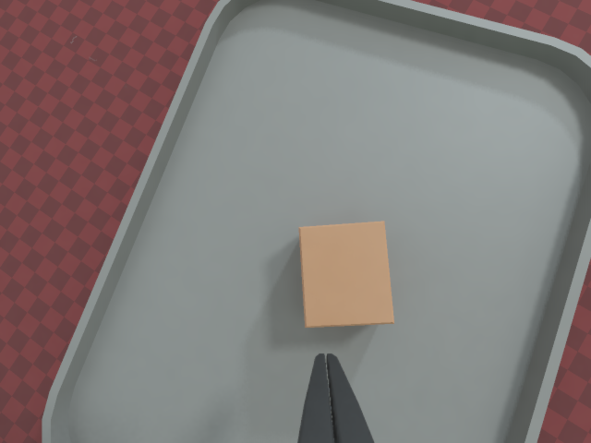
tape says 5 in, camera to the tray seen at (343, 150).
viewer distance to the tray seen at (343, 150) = 5 in.
